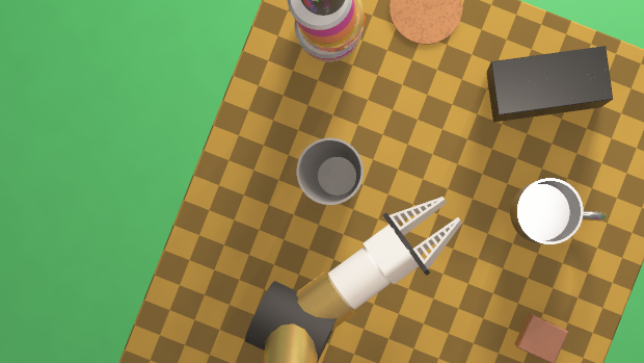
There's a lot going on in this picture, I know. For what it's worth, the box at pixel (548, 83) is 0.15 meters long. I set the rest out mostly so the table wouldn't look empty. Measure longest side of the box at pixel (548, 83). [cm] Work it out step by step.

Actual size = 15.0 cm, as given
Answer: 15.0 cm
